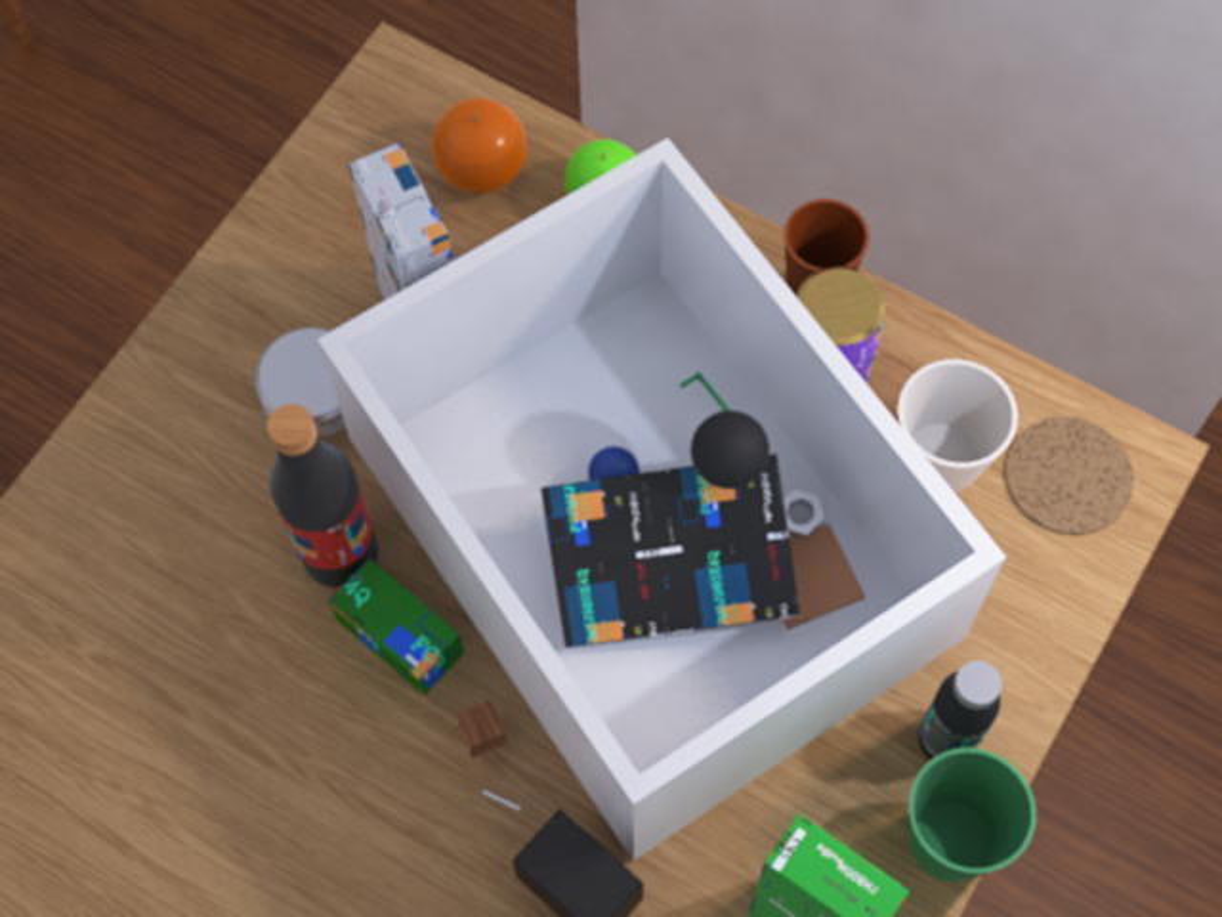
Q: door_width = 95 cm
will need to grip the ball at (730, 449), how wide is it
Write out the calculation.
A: Distance from the camera ≈ 134.7 cm
Edges: (692, 449), (768, 449)
Size in pixels = 768 - 692 = 76 px
Focal length ≈ 1900 px
Real size = distance from the camera × size in pixels / focal length = 134.7 × 76 / 1900 = 5.4 cm
